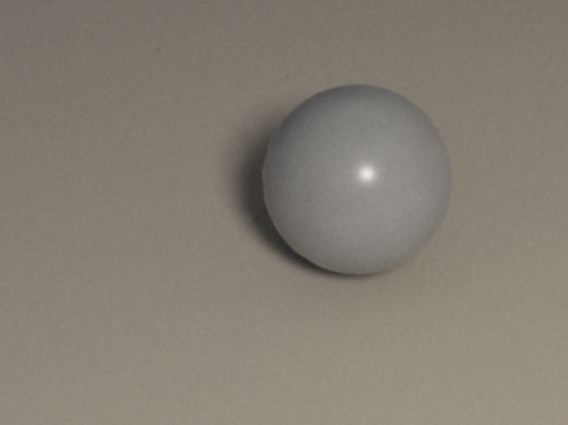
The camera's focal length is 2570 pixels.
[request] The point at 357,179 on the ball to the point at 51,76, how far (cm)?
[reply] Roughly 12.8 centimeters in a straight line.
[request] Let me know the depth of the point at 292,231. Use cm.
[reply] Maybe 56.9 centimeters.
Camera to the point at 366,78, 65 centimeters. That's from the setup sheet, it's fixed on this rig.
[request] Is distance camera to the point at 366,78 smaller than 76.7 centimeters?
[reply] Yes
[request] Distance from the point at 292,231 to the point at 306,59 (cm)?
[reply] 10 centimeters
